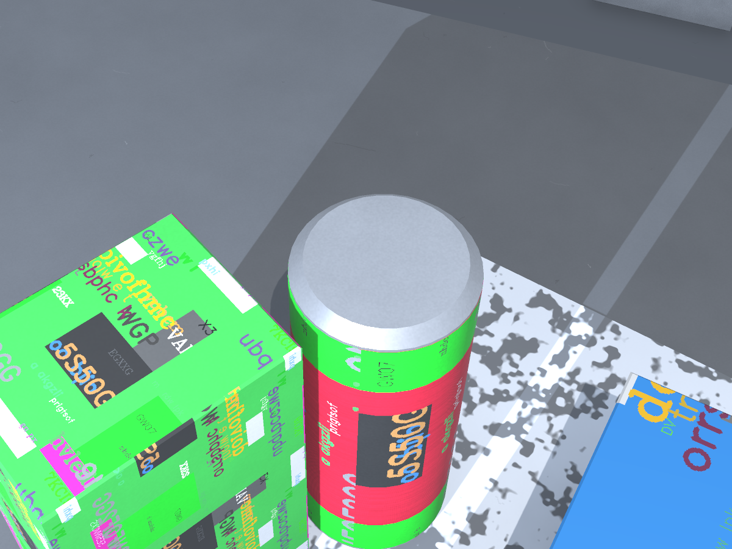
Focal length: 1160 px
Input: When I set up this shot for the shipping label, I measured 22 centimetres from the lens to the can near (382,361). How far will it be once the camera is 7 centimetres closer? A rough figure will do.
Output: 15 centimetres.
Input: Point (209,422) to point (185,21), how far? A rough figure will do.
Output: ~23 centimetres.
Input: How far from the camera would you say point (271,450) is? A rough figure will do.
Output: ~24 centimetres.
